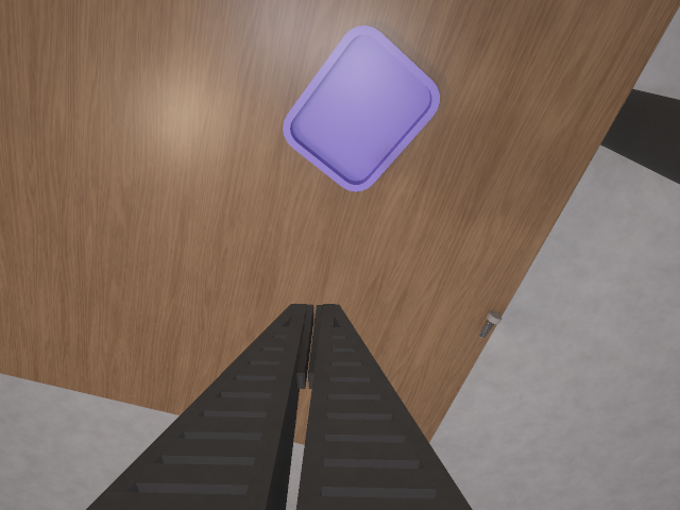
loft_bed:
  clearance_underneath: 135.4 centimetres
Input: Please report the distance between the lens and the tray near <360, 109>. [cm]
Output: 38.4 centimetres
